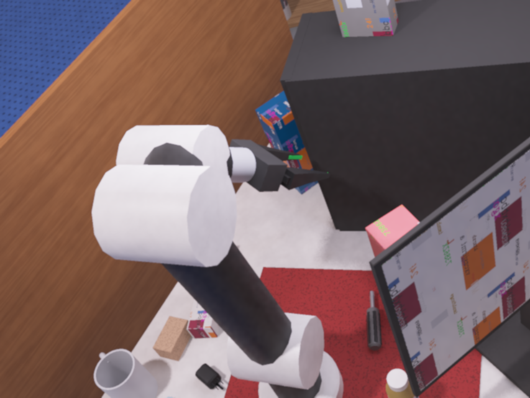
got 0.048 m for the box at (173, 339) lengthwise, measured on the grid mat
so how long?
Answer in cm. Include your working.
Physical size ≈ 4.8 cm (from the question)
No estimate is needed, so the answer is 4.8 cm.
